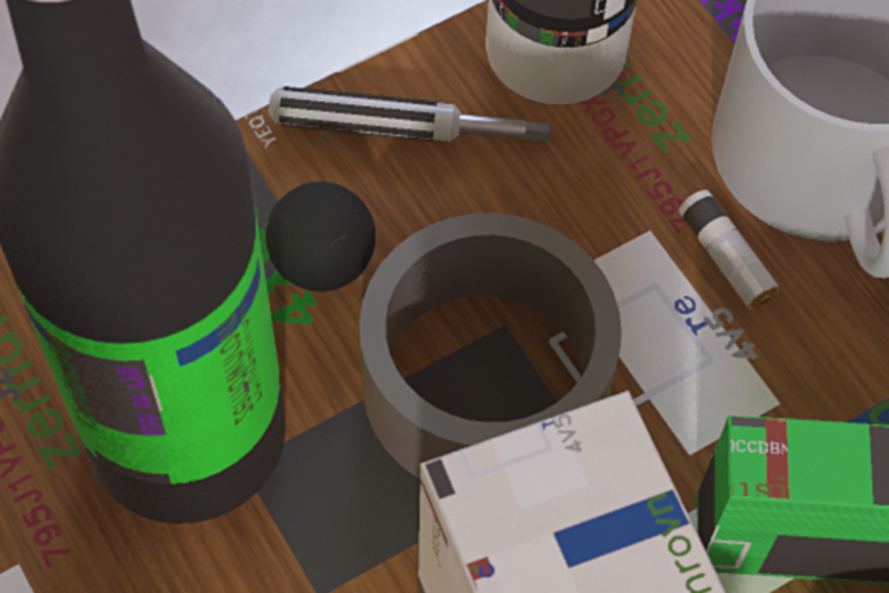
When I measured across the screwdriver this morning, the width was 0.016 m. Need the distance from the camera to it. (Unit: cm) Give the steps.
True size = 1.6 cm (from the question)
Opposite edges: (407, 138), (411, 99)
Size in the image = √((411 − 407)² + (138 − 99)²) = 39 px
Focal length ≈ 1780 px
Distance from the camera = focal length × true size ÷ size in the image = 1780 × 1.6 ÷ 39 = 73.0 cm
